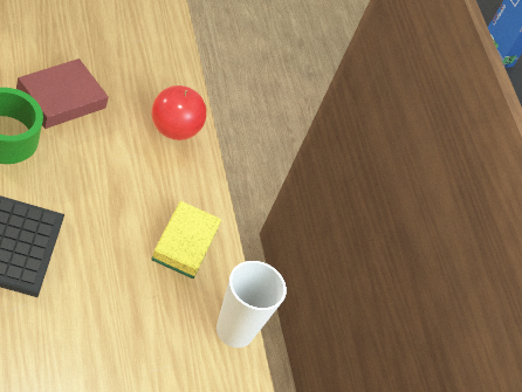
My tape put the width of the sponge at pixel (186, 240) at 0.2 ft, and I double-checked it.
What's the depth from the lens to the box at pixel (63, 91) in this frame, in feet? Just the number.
5.1

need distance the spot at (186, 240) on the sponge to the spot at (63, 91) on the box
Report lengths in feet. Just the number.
0.9

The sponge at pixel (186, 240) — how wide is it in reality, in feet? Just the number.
0.2

